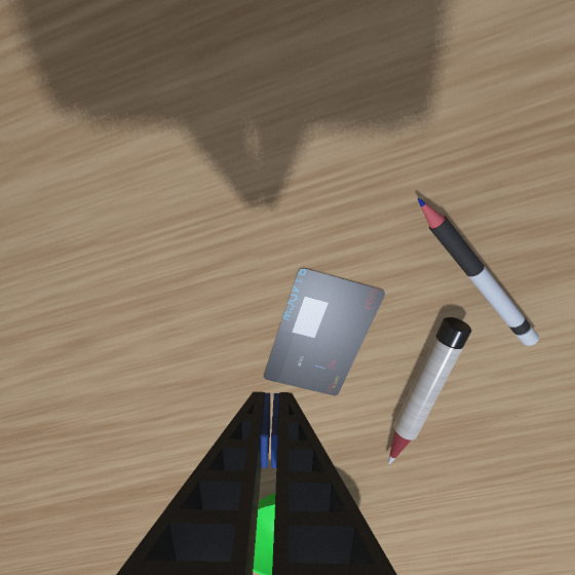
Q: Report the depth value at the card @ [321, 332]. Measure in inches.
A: 8.7 inches.
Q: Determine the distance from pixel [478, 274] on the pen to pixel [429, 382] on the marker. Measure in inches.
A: 2.9 inches.
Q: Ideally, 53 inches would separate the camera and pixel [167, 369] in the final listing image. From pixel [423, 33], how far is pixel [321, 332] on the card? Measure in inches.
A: 6.3 inches.
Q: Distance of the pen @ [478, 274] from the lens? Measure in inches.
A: 7.5 inches.
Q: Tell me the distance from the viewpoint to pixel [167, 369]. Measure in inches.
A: 9.3 inches.
